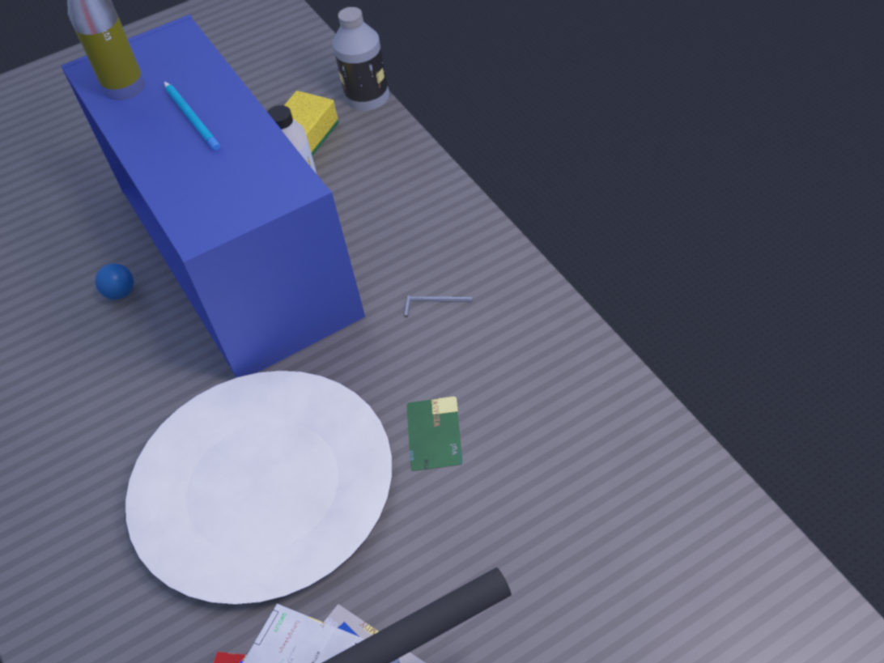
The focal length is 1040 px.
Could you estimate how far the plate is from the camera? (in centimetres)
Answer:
~106.4 cm
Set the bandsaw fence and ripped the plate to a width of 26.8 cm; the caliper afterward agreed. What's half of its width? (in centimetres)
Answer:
13.4 cm
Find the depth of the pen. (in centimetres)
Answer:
~111.5 cm
